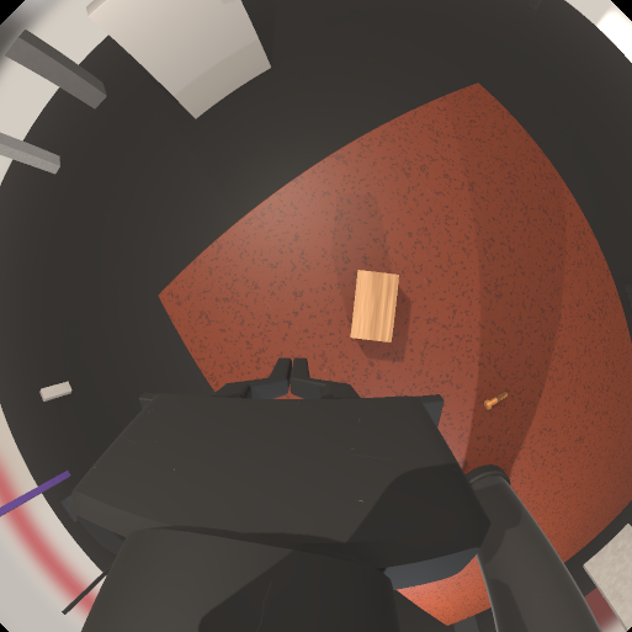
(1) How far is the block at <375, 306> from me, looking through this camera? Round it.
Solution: Approx. 26 centimeters
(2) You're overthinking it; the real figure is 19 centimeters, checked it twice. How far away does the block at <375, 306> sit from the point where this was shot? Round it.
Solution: 19 centimeters
